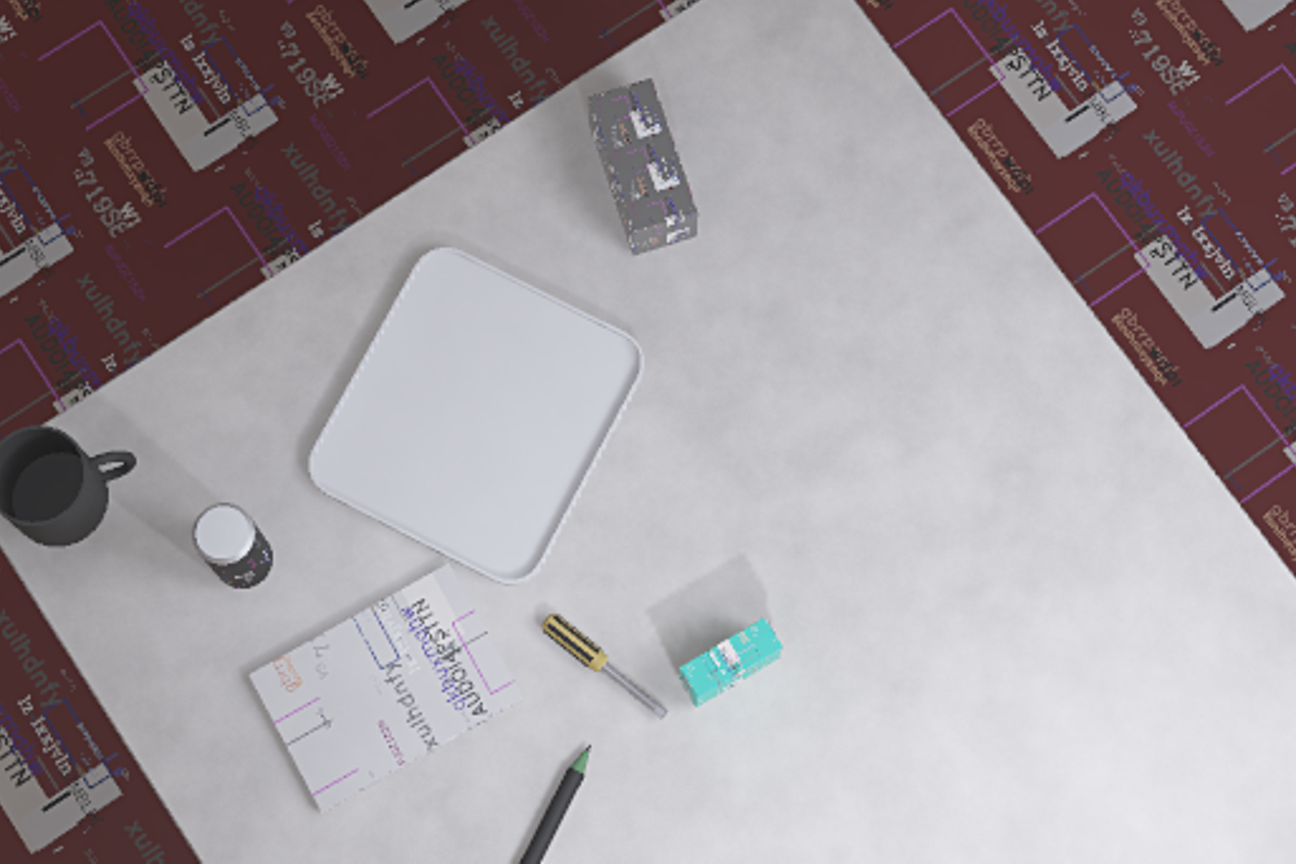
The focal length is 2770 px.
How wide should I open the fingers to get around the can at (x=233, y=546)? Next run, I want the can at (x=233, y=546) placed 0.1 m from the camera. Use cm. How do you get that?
Distance ≈ 234.5 cm
Opposite edges: (208, 564), (256, 528)
Size in pixels = sqrt((256 - 208)^2 + (564 - 528)^2) = 60 px
Actual size = distance * size in pixels / focal length = 234.5 * 60 / 2770 = 5.1 cm
